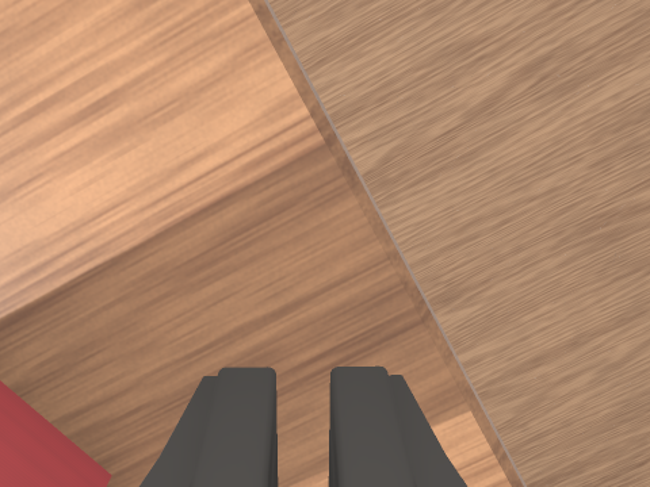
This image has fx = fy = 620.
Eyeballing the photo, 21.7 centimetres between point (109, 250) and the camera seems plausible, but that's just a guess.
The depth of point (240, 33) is 9.2 centimetres.
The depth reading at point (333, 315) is 10.6 centimetres.
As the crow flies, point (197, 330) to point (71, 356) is 2.3 centimetres.
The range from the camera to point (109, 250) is 10.1 centimetres.
